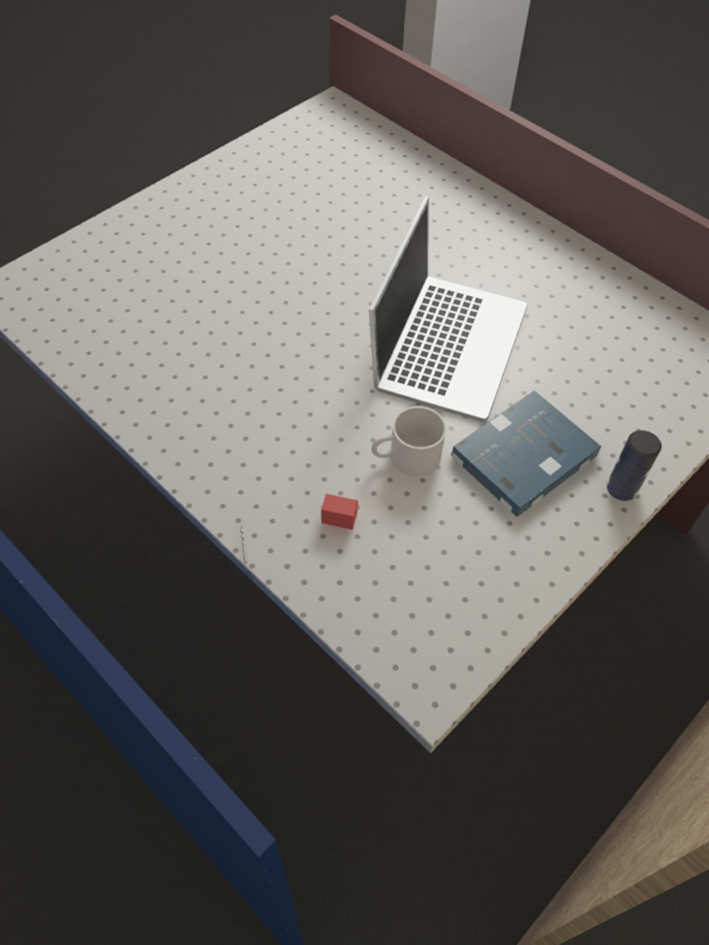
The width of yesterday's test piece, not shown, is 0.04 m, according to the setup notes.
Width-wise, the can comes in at 0.05 m.
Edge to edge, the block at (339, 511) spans 0.06 m.
